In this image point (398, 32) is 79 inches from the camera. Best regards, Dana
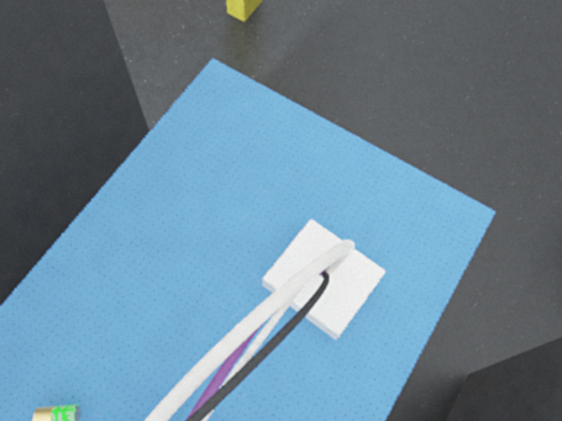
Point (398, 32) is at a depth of 79 inches.
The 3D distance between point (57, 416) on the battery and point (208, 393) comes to 12.6 inches.
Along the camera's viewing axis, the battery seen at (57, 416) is 26 inches out.
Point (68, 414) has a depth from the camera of 26 inches.
